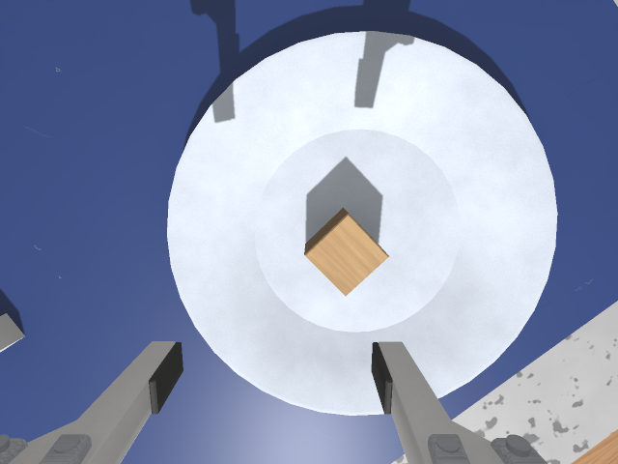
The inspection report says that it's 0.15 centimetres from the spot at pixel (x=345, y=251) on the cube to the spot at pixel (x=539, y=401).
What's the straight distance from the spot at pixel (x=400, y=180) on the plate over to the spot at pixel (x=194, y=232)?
13.3 centimetres.
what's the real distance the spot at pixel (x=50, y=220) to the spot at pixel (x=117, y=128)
7.8 centimetres.
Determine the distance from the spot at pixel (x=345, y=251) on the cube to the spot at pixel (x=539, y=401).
It looks closer to 19.2 centimetres, so I'd double-check that 0.15 centimetres.
